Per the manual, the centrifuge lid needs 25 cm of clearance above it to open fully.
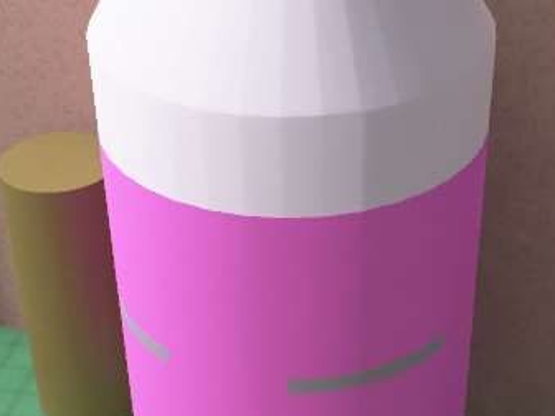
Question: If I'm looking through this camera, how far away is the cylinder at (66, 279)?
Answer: 26.1 cm

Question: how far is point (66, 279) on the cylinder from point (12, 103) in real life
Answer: 4.8 cm

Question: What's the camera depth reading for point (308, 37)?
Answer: 16.5 cm

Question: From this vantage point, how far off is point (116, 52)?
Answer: 17.8 cm

